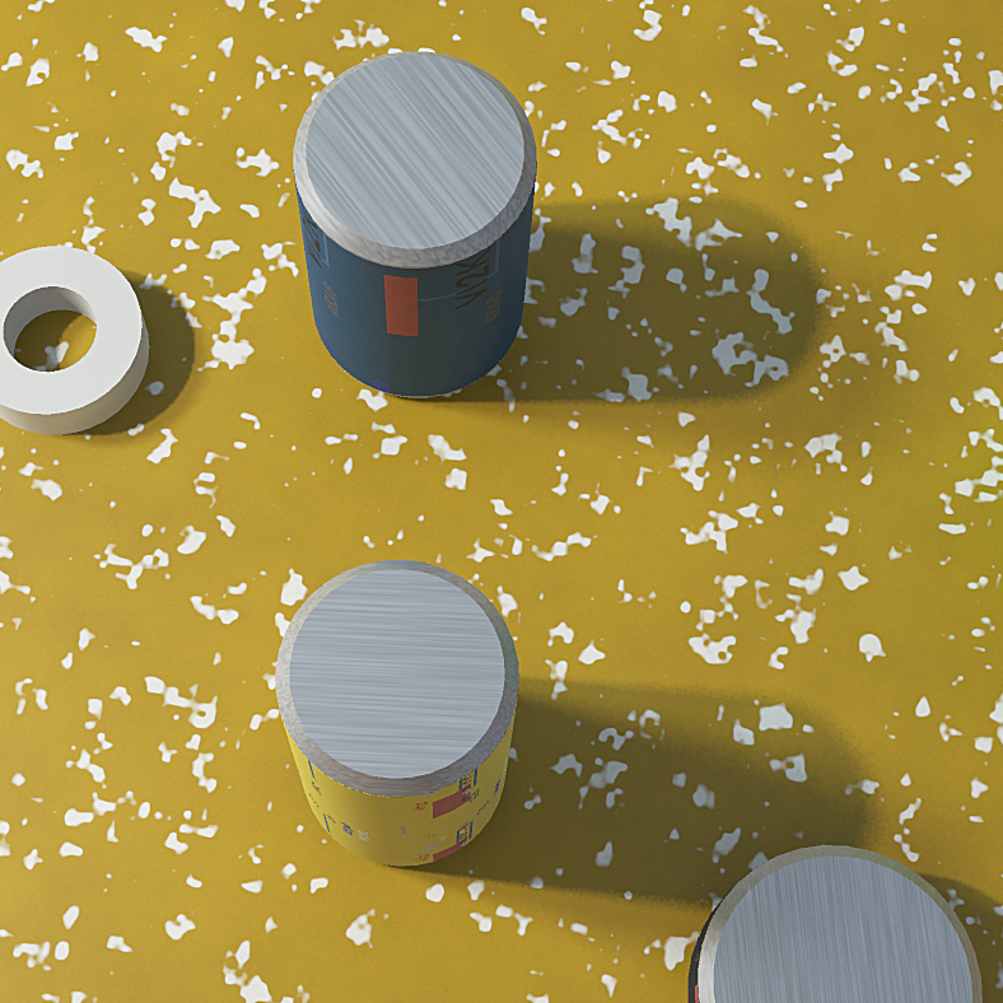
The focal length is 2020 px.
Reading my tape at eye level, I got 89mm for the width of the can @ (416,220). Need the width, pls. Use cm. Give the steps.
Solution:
Real size ≈ 8.9 cm (your figure)
There's nothing to calculate: the width is 8.9 cm.
